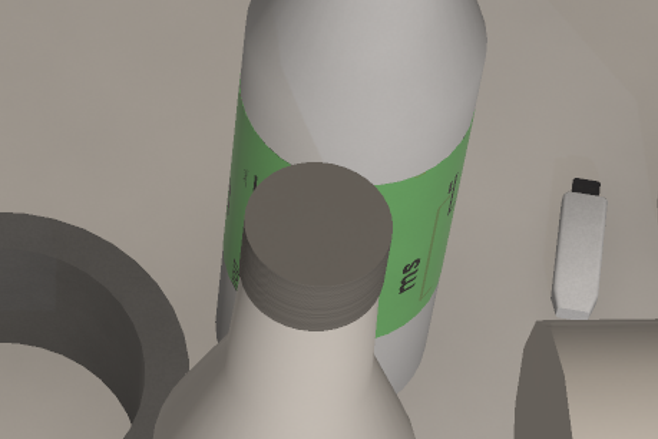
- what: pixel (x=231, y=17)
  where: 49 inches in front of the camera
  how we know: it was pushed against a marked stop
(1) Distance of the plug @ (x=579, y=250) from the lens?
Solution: ~46.7 inches
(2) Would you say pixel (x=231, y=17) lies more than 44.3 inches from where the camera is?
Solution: yep
